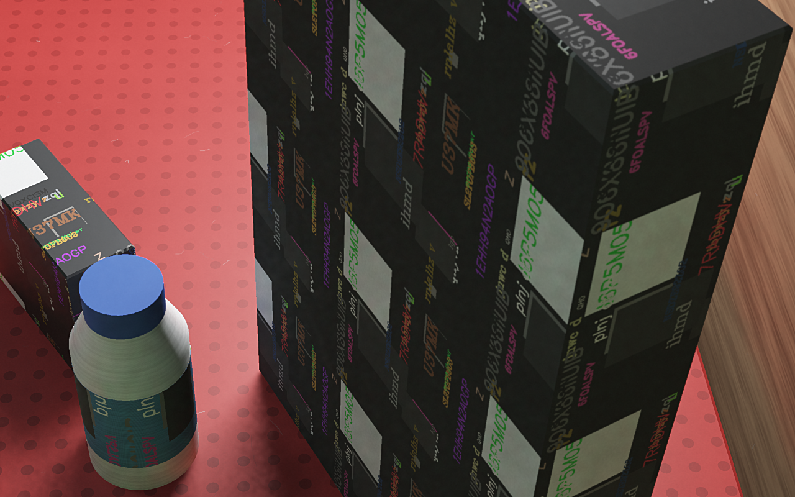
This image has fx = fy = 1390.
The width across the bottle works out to 4.3 centimeters.
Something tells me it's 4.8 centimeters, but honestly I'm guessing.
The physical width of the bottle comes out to 4.3 centimeters.
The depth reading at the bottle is 50.6 centimeters.
